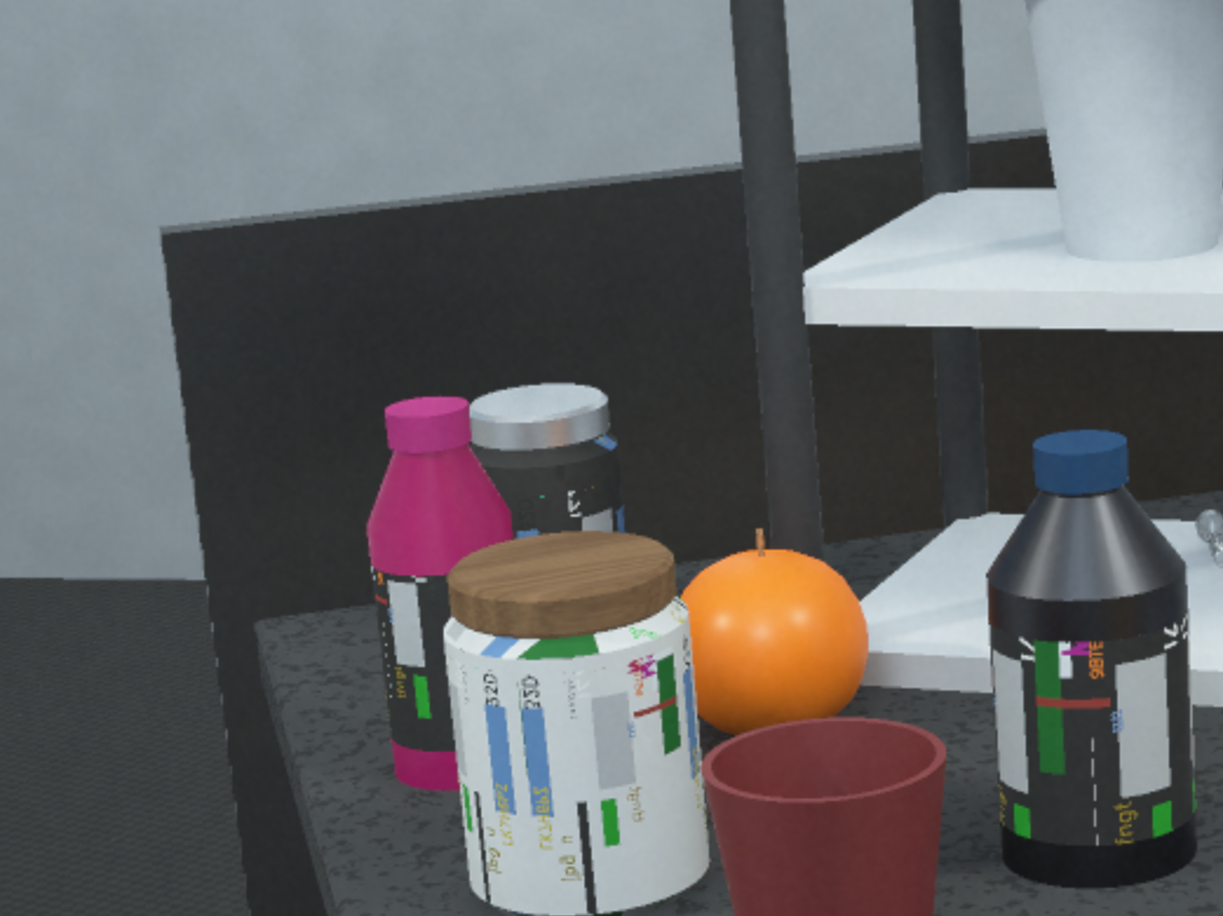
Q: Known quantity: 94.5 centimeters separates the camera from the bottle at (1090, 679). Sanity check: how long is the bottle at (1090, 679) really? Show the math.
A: Depth = 94.5 cm (given)
Edge pixels: (1080, 430), (1099, 885)
Apparent span = √((1099 - 1080)² + (885 - 430)²) = 455 px
Focal length ≈ 3440 px
True span = depth × apparent span / focal length = 94.5 × 455 / 3440 = 12.5 cm
